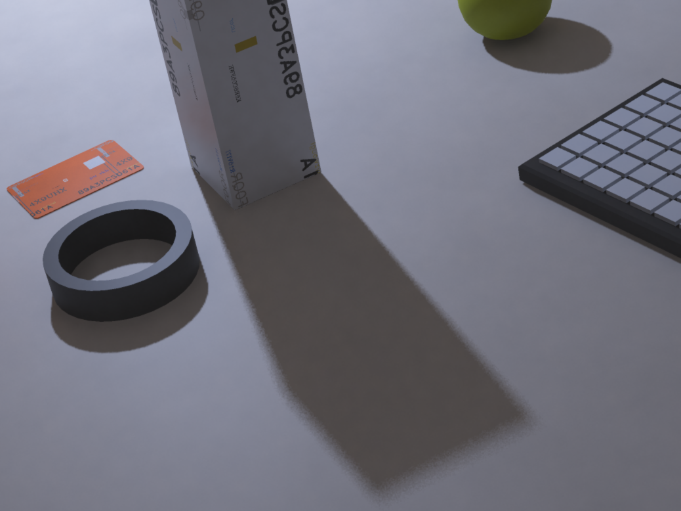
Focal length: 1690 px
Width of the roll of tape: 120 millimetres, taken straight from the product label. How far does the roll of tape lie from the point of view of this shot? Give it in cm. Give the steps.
Actual size = 12.0 cm (from the question)
Edge pixels: (49, 283), (194, 237)
Size in pixels = √((194 − 49)² + (283 − 237)²) = 152 px
Distance = focal length × actual size ÷ size in pixels = 1690 × 12.0 ÷ 152 = 133.4 cm
